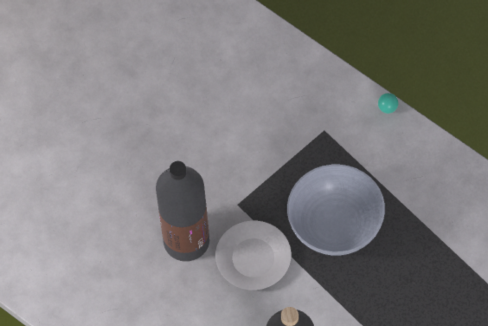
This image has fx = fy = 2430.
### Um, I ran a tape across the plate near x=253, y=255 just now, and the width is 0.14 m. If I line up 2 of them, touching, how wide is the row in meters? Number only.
0.28

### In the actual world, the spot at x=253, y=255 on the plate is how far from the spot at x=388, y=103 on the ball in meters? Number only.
0.4

